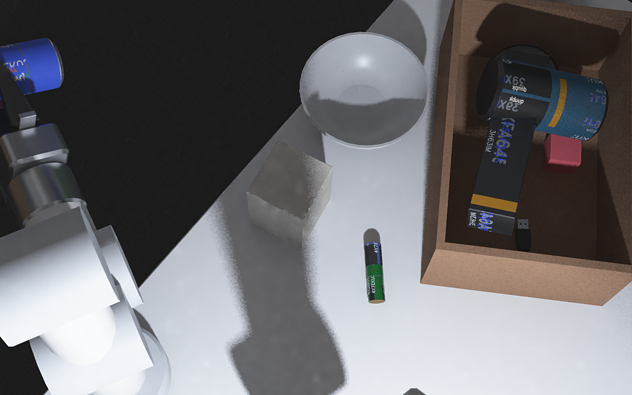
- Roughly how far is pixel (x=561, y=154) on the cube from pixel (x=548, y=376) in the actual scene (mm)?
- 245 millimeters.
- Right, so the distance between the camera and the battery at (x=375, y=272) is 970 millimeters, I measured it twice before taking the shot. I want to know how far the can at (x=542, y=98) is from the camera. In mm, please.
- 908 millimeters.
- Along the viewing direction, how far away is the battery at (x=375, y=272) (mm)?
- 970 millimeters.
